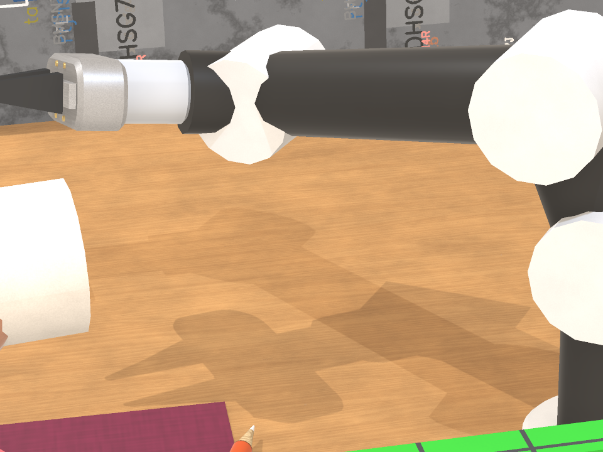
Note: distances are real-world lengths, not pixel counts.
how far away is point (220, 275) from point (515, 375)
Looks like 1 ft.
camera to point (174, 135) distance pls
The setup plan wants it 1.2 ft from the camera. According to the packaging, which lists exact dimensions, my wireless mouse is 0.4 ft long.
Roughly 6.3 ft.
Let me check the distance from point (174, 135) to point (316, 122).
~1.8 ft
